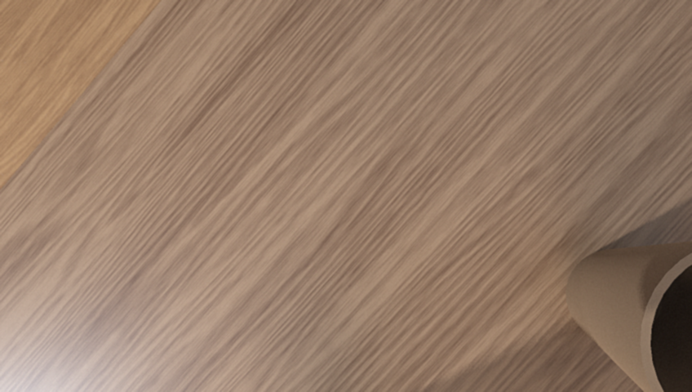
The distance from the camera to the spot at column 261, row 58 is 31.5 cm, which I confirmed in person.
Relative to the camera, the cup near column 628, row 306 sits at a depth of 18.3 cm.
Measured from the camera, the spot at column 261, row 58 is 31.5 cm away.
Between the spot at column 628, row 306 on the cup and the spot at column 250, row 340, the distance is 21.8 cm.
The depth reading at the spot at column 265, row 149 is 31.1 cm.
